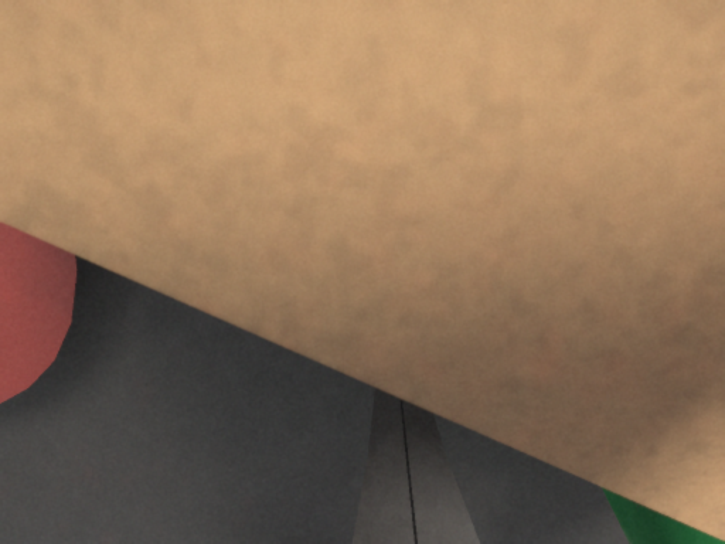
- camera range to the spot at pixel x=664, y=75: 1.3 cm
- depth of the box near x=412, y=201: 1.6 cm
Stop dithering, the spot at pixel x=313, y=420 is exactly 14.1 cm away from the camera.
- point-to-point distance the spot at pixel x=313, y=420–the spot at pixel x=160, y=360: 6.1 cm
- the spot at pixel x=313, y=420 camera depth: 14.1 cm
